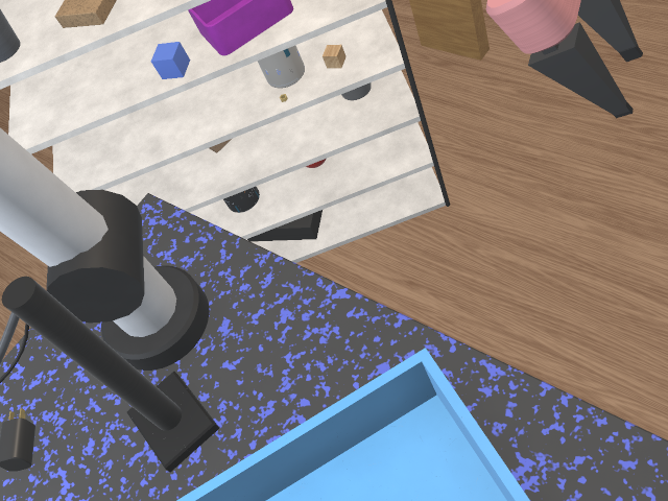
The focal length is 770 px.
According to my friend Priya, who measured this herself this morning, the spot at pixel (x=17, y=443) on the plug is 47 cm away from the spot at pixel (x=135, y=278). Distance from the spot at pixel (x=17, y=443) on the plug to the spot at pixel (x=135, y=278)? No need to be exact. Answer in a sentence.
Going straight from the spot at pixel (x=17, y=443) on the plug to the spot at pixel (x=135, y=278) covers 47 cm.
